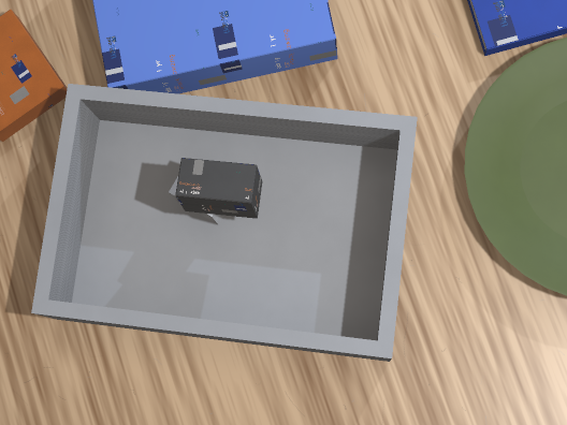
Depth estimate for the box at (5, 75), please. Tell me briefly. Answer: The depth at the box at (5, 75) is 976 millimetres.
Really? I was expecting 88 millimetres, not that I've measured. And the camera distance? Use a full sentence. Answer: The distance from the camera to the box at (5, 75) is 976 millimetres.
